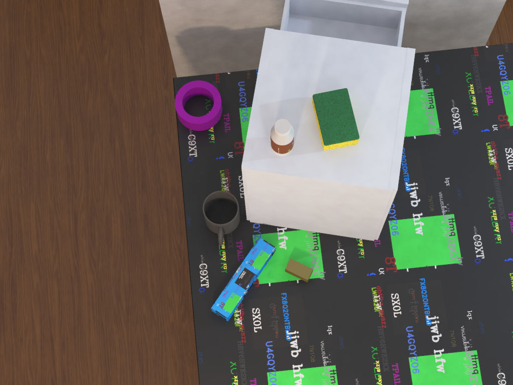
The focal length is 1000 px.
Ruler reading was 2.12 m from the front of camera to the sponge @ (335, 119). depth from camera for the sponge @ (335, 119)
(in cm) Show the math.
Distance = 212.0 cm (as stated)
Answer: 212.0 cm
